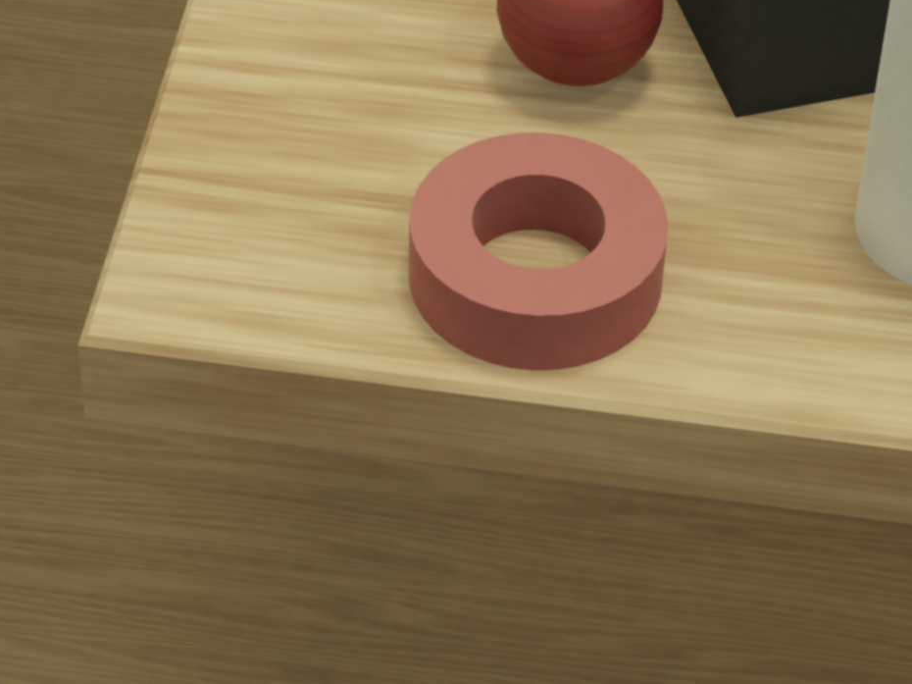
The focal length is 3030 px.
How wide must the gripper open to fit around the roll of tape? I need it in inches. 2.4
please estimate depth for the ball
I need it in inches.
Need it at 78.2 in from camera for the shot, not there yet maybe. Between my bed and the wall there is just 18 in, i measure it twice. 29.7
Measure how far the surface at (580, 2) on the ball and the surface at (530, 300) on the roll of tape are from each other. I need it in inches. 3.5
